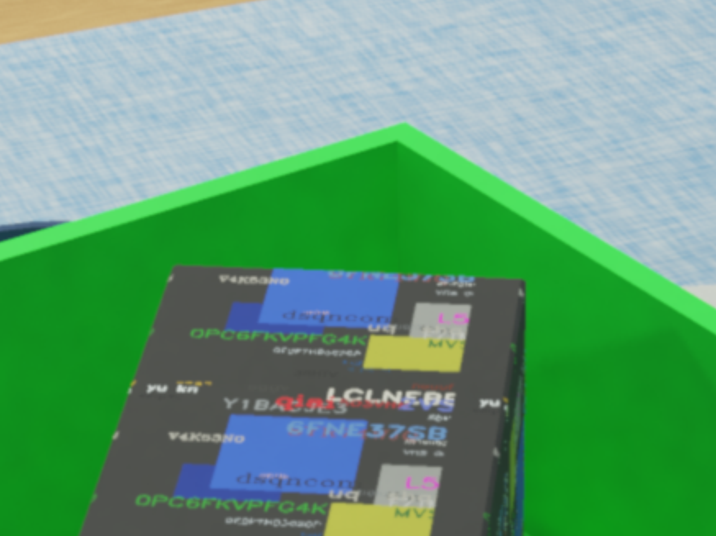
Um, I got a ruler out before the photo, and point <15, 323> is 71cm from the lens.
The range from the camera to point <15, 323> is 71cm.
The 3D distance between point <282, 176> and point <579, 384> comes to 7.6cm.
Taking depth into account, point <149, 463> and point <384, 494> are 4cm apart.
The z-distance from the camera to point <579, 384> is 71.5cm.
